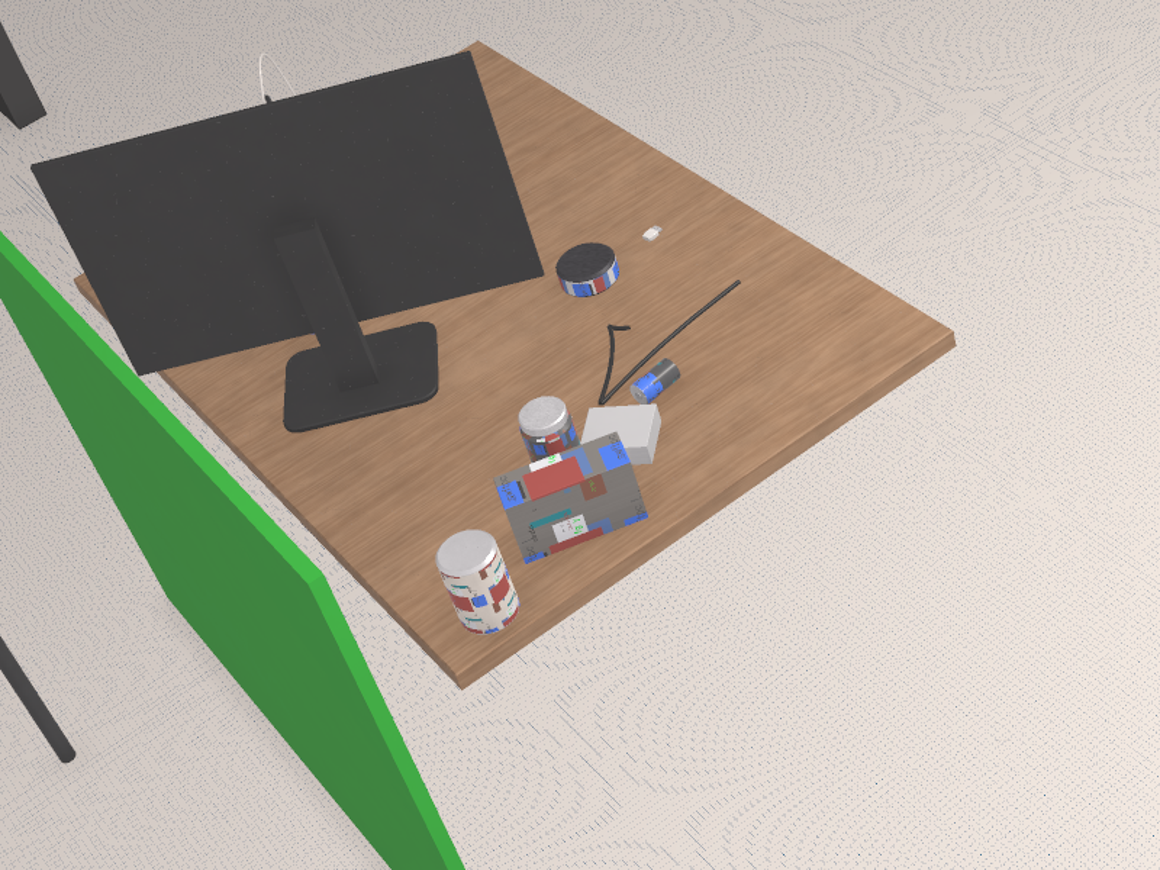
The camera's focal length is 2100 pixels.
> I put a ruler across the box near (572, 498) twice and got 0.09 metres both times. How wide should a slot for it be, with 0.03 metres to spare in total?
0.12 metres
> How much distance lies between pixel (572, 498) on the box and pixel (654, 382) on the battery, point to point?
around 0.21 metres
